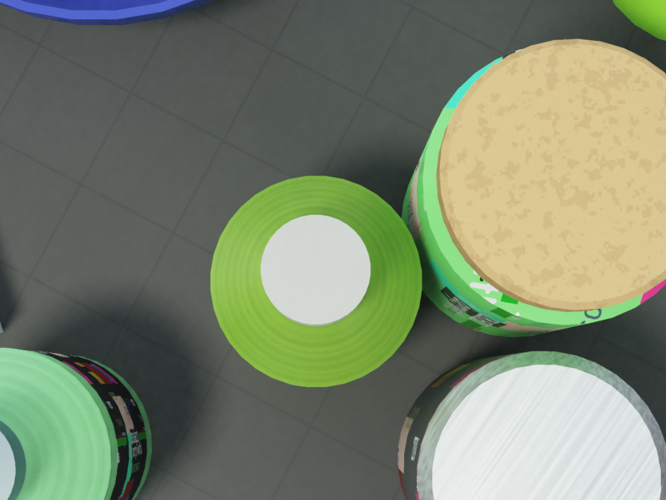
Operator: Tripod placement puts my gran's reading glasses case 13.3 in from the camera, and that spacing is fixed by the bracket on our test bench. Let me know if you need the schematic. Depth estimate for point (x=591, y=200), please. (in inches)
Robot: 14.8
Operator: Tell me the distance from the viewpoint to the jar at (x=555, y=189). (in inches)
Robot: 14.8
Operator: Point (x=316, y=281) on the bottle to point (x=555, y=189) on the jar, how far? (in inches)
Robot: 2.8
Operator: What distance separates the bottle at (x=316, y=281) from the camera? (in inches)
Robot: 14.7
